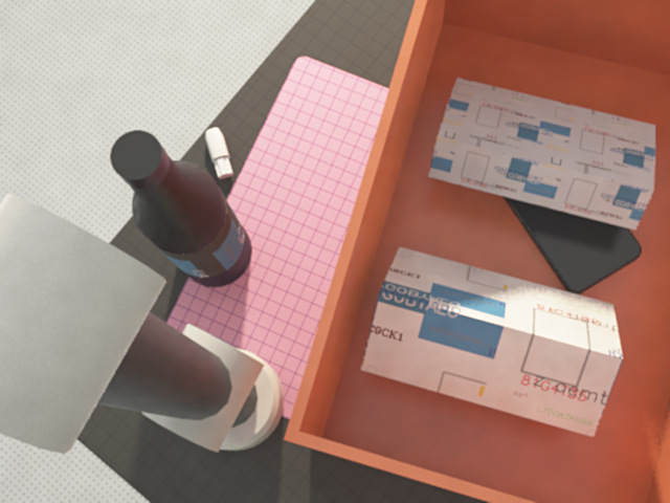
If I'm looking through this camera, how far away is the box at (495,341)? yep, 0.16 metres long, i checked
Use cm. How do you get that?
Physical span = 16.0 cm (given)
Opposite edges: (376, 305), (617, 374)
Apparent span = √((617 - 376)² + (374 - 305)²) = 251 px
Focal length ≈ 870 px
Depth = focal length × physical span / apparent span = 870 × 16.0 / 251 = 55.5 cm
